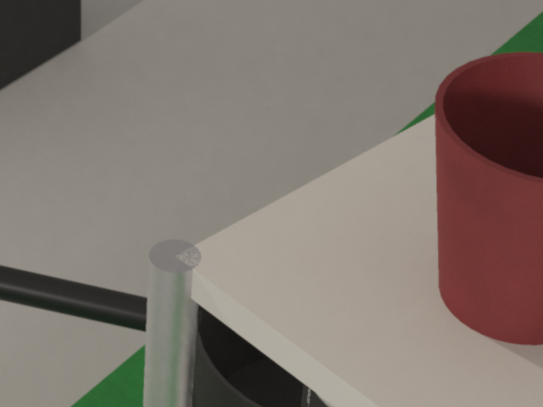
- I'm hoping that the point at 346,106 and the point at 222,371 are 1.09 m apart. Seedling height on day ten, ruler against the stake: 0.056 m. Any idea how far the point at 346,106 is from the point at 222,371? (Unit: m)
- 1.45 m
